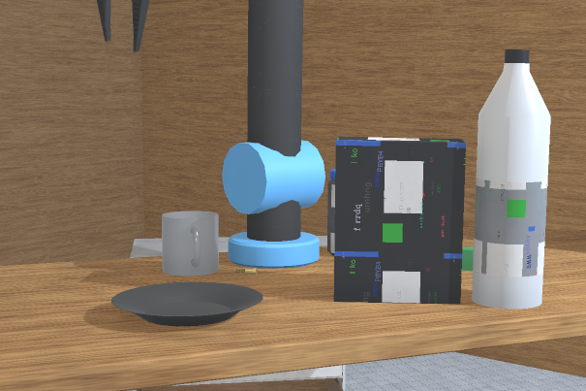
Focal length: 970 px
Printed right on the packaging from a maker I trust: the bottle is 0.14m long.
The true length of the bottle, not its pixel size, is 0.14m.
